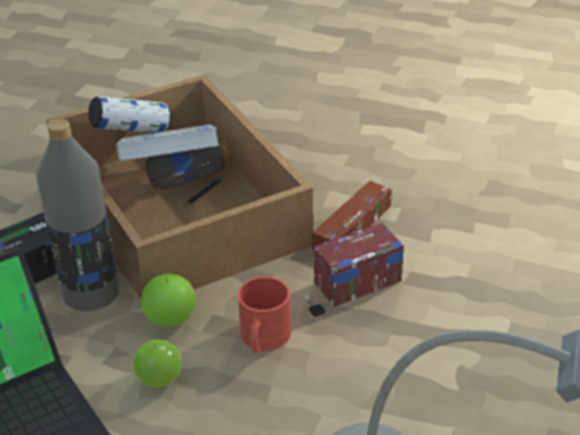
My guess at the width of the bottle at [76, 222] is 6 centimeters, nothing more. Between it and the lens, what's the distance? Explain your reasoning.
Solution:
Actual size ≈ 8.5 cm
Edges: (46, 220), (104, 209)
Apparent size = sqrt((104 - 46)^2 + (220 - 209)^2) = 59 px
Focal length ≈ 1060 px
Distance = focal length * actual size / apparent size = 1060 * 8.5 / 59 = 152.7 cm
